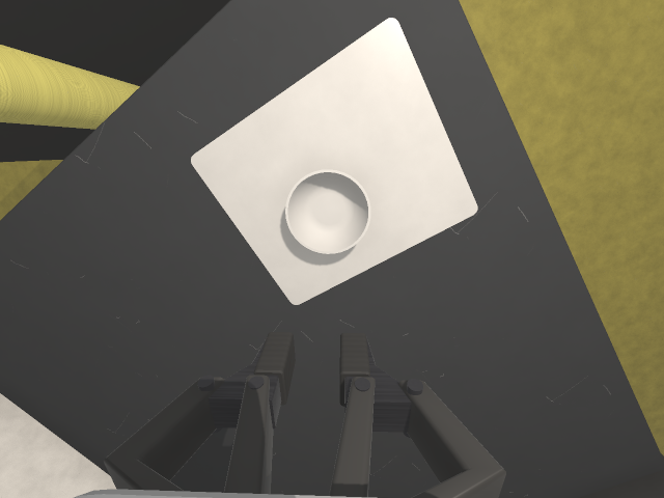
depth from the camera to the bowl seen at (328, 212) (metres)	0.36
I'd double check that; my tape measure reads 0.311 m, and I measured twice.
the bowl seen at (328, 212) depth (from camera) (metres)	0.311
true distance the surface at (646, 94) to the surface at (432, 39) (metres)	1.239
